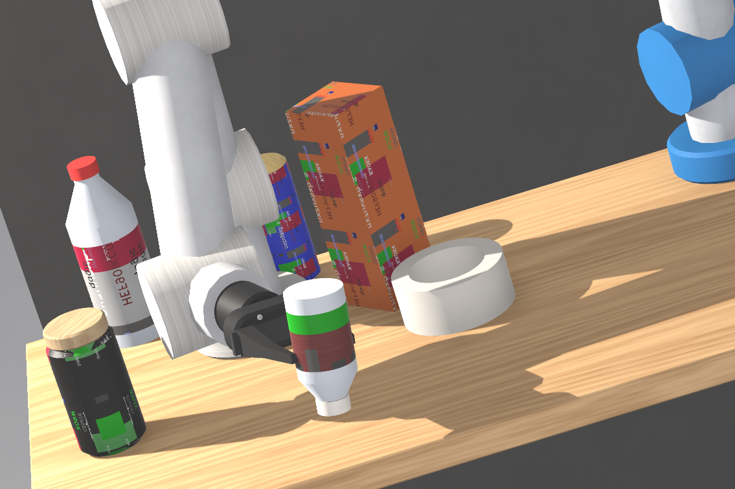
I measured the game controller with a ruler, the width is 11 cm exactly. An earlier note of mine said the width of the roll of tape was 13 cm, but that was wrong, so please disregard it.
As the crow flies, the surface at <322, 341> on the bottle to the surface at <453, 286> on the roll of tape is 31 cm.
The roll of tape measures 11 cm across.
